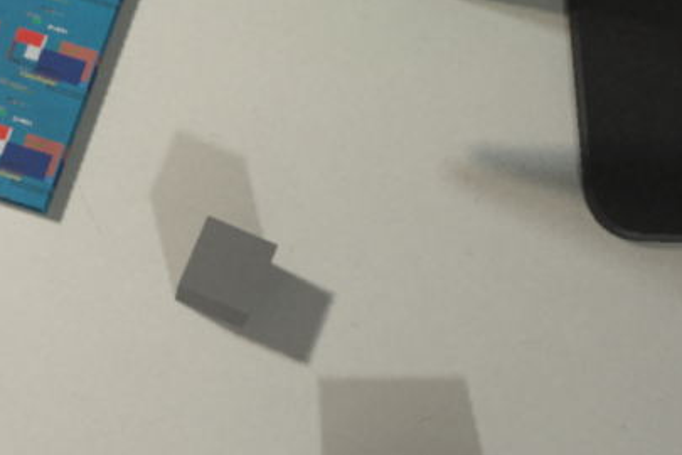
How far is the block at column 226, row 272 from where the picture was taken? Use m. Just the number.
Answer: 0.614
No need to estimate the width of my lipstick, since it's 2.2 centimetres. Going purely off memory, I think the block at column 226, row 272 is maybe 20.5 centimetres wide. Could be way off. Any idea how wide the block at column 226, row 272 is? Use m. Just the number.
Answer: 0.034
